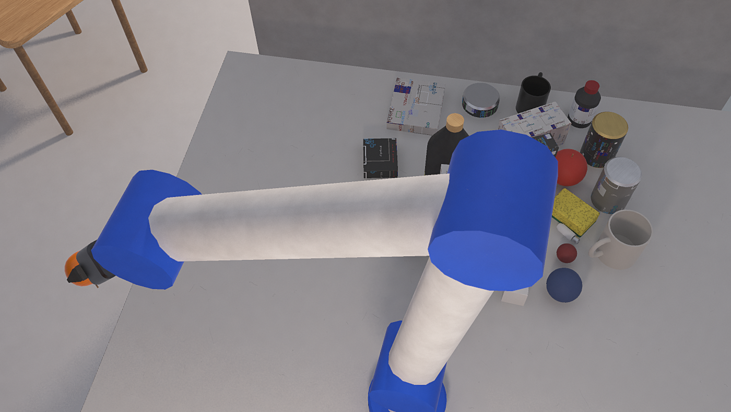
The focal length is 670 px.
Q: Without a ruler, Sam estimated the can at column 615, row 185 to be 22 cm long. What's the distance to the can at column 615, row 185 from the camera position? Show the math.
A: Actual size ≈ 12.4 cm
Endpoints: (602, 212), (629, 159)
Size in pixels = √((629 - 602)² + (212 - 159)²) = 59 px
Distance from the camera = focal length × actual size / size in pixels = 670 × 12.4 / 59 = 140.8 cm
